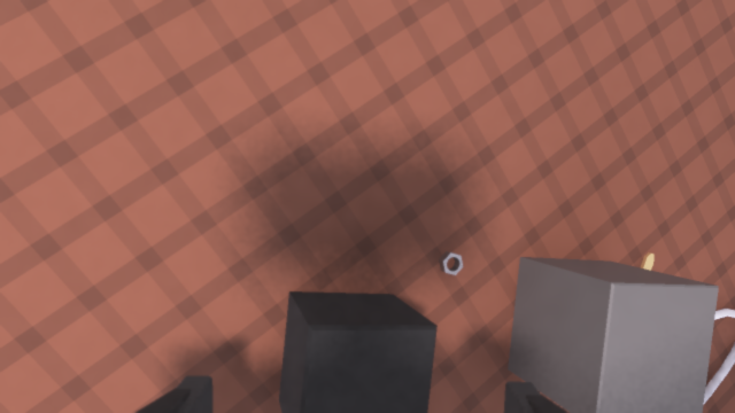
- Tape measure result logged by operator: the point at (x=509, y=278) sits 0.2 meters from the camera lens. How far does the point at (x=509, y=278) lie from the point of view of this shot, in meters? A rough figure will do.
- 0.2 meters
